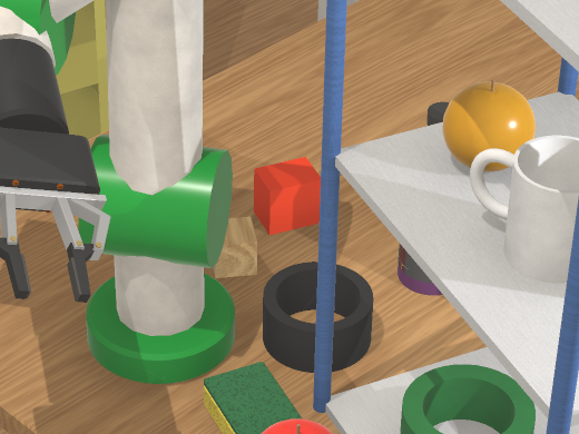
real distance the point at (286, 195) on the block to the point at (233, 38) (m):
1.85
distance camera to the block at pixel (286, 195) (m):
1.78
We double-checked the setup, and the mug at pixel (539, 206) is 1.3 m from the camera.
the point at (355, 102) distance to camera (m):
2.01
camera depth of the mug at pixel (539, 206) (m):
1.3
